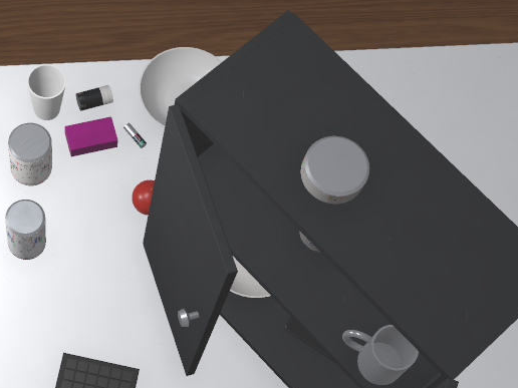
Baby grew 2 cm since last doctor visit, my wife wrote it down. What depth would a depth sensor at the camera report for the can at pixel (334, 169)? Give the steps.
Real size ≈ 8.2 cm
Edge pixels: (306, 155), (363, 184)
Size in pixels = √((363 - 306)² + (184 - 155)²) = 64 px
Focal length ≈ 1230 px
Distance = focal length × real size / size in pixels = 1230 × 8.2 / 64 = 157.6 cm
